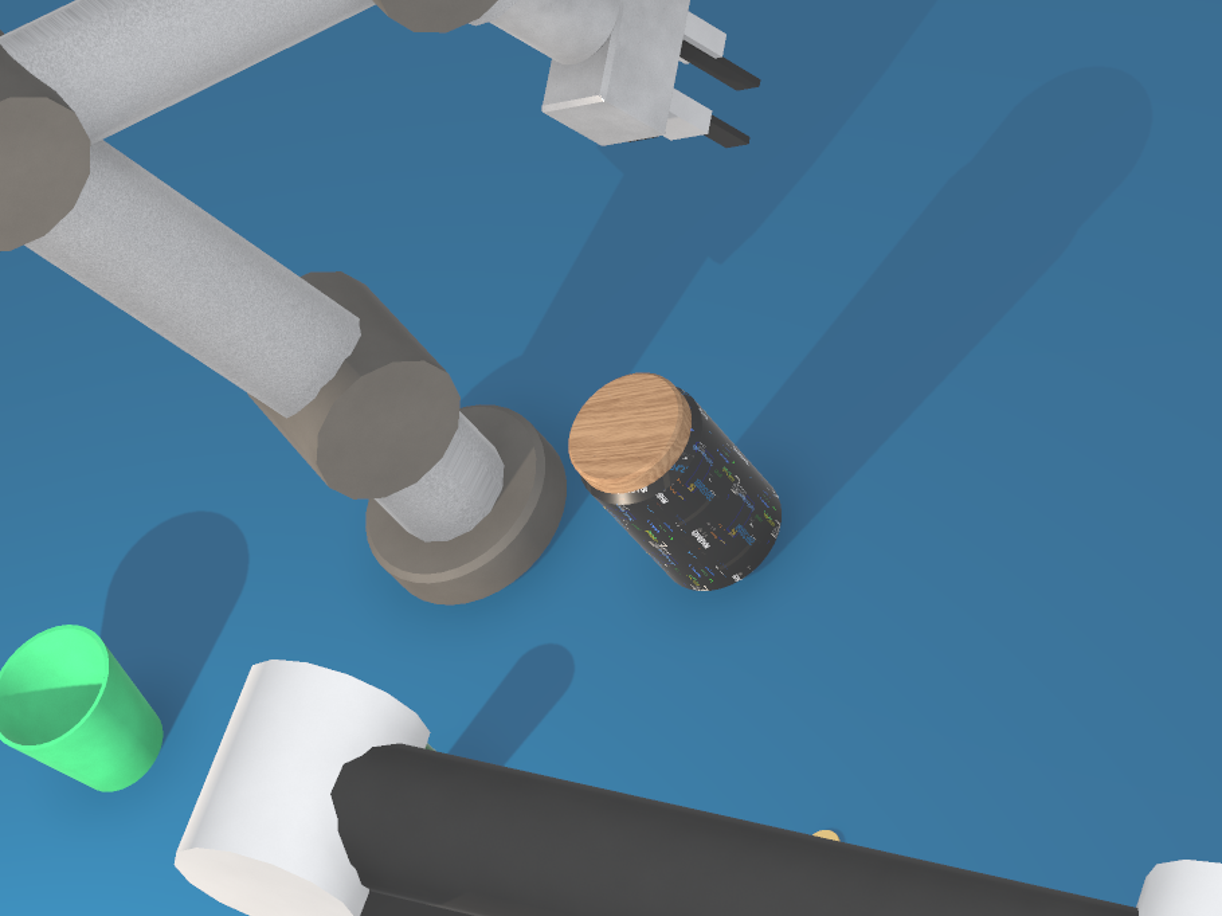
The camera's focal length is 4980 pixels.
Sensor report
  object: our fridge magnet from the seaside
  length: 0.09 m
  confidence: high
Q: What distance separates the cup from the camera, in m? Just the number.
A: 3.08
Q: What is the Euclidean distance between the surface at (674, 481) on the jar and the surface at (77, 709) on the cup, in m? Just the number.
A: 0.47
